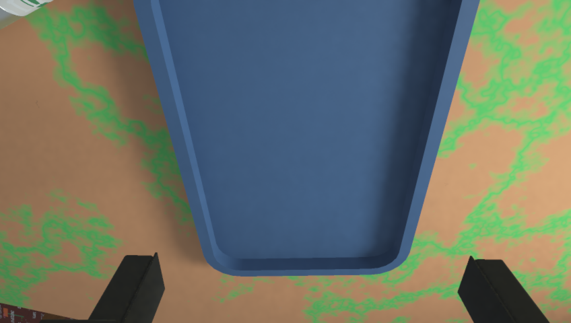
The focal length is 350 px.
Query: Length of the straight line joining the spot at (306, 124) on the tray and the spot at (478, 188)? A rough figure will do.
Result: 0.11 meters
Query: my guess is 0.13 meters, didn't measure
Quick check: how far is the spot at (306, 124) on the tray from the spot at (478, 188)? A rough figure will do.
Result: Estimated: 0.11 meters.
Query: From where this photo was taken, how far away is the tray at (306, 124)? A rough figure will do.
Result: 0.17 meters, roughly.
